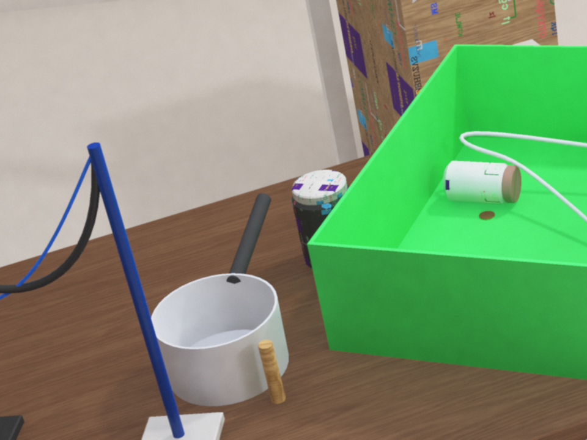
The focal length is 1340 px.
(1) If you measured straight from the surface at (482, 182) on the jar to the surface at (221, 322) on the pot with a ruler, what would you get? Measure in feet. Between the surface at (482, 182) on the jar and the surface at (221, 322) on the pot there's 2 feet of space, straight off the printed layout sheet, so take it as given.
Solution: 2 feet.
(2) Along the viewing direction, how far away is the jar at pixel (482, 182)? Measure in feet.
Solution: About 8.9 feet.
